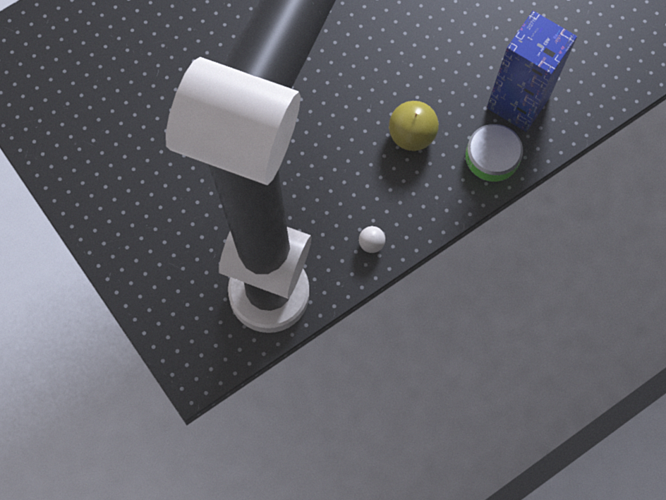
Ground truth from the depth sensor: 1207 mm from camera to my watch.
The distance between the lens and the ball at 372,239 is 1811 mm.
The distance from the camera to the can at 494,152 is 1864 mm.
